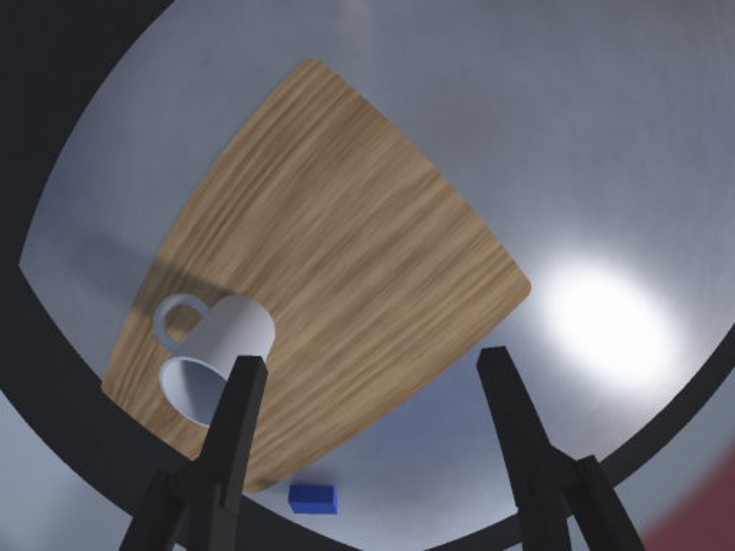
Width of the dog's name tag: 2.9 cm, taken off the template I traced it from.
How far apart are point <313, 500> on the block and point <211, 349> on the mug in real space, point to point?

Roughly 34.3 cm.

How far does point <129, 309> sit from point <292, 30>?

Close to 34.7 cm.

